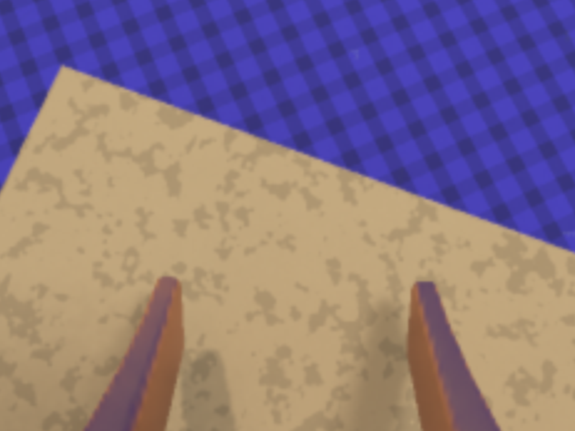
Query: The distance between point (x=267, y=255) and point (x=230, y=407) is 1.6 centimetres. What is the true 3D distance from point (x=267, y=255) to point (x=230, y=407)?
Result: 1.6 centimetres
